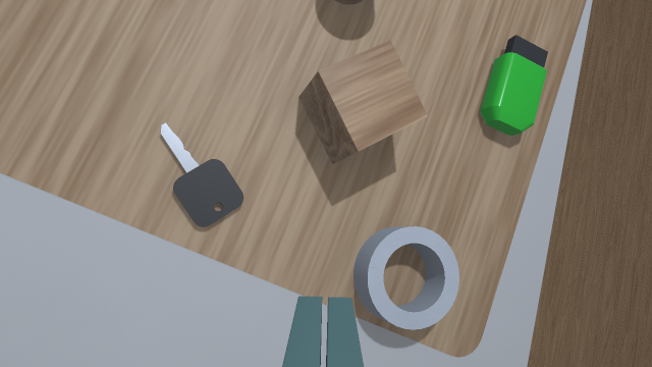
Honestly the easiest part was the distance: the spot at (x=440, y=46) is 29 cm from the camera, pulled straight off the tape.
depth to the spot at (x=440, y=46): 29 cm
